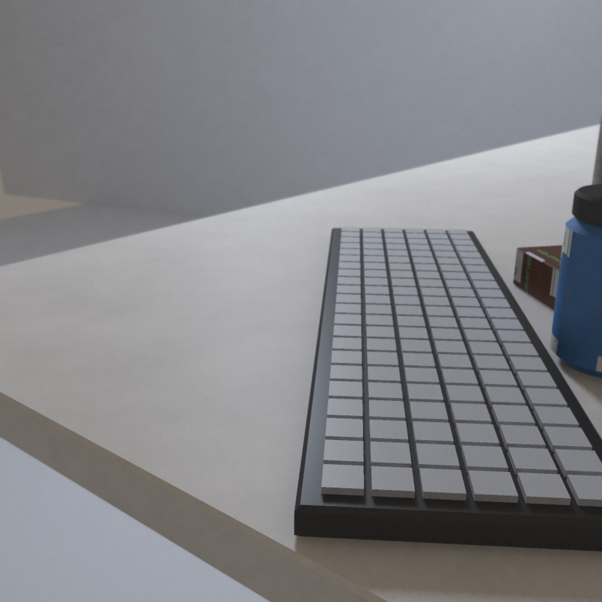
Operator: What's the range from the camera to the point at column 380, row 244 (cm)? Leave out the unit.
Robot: 61
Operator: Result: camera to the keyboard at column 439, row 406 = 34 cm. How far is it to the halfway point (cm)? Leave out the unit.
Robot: 17
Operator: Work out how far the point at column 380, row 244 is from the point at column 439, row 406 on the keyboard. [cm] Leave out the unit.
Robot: 29
